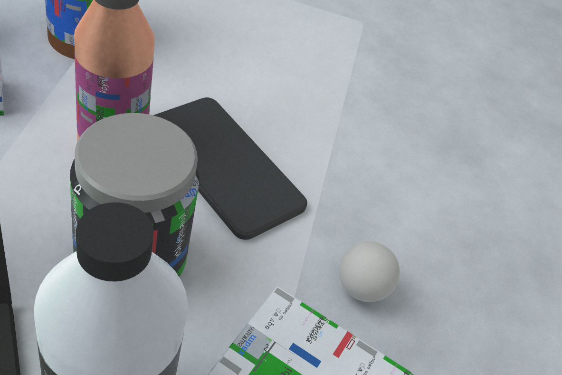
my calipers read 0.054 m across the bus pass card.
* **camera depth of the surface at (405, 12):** 0.762 m
